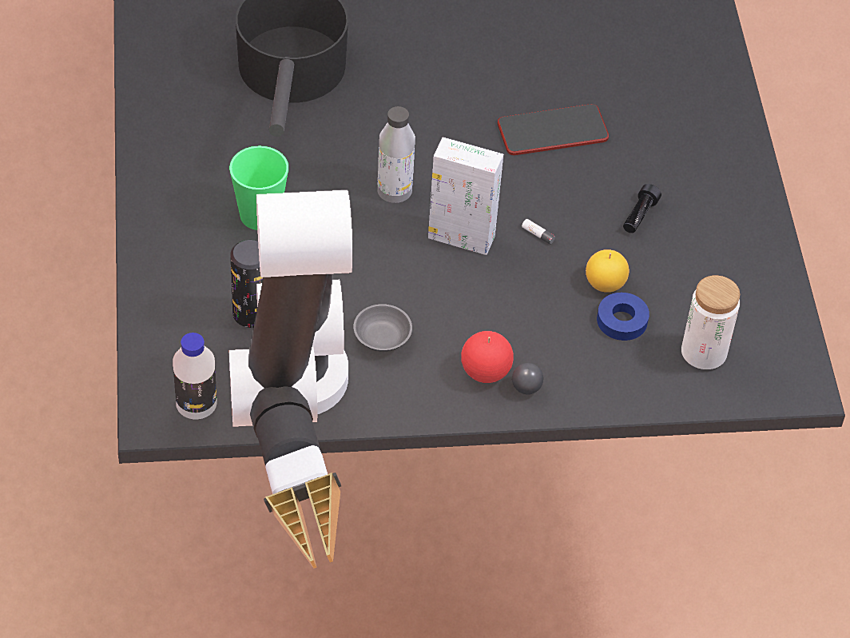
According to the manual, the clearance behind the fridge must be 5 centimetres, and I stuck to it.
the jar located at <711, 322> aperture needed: 6 centimetres
